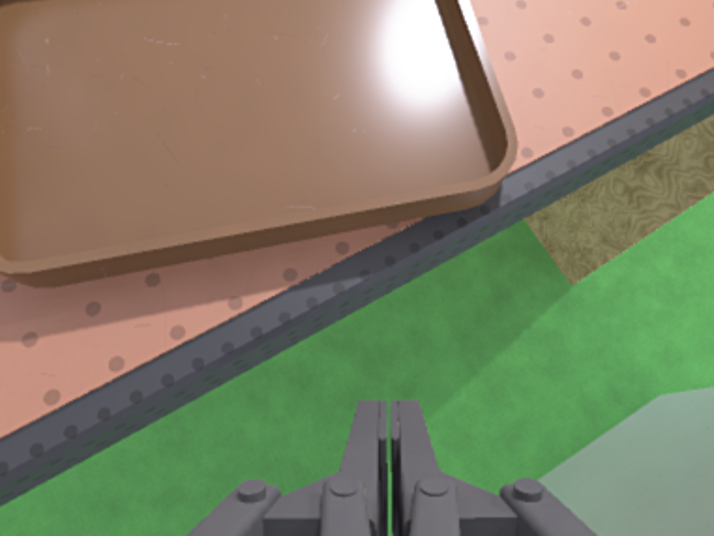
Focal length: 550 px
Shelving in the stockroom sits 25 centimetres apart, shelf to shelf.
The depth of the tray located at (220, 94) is 17.1 centimetres.
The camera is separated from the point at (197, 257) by 15.6 centimetres.
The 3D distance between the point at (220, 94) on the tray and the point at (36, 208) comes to 6.2 centimetres.
